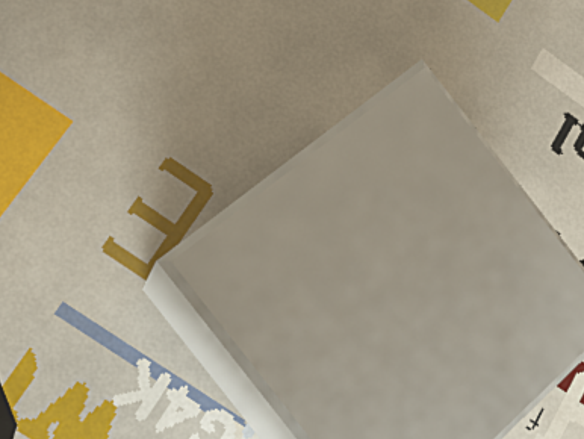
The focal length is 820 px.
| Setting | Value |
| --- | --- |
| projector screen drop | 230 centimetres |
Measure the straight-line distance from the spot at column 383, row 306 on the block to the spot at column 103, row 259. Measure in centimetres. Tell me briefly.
Around 6.5 cm.

